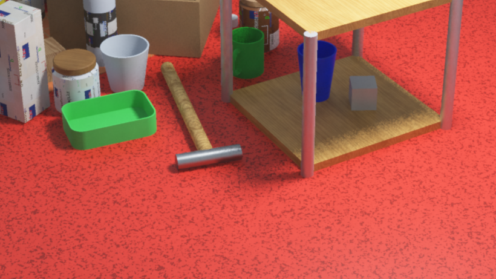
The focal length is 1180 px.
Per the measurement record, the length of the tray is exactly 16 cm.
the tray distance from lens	205 cm
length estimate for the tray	16 cm
